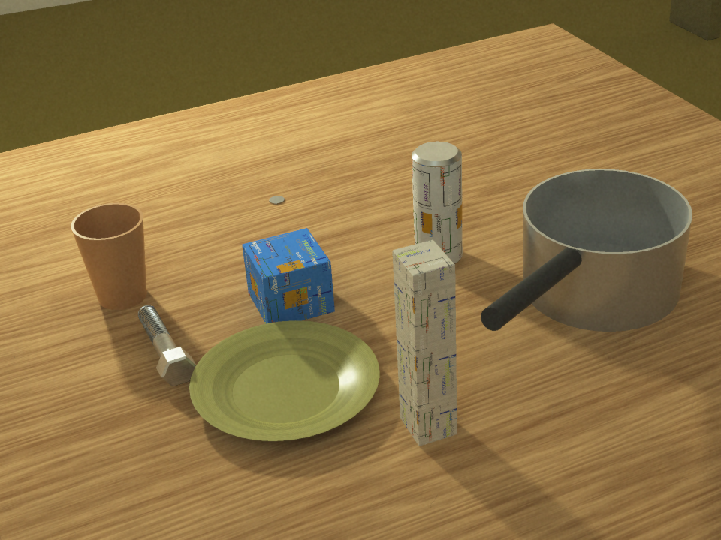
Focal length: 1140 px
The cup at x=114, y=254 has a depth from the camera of 1182 millimeters.
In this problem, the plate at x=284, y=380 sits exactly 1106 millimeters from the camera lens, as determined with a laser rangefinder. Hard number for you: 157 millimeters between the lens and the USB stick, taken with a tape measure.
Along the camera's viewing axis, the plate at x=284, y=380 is 1106 millimeters out.
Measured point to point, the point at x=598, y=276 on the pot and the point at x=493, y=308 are 180 millimeters apart.
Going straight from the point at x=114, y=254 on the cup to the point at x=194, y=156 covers 363 millimeters.
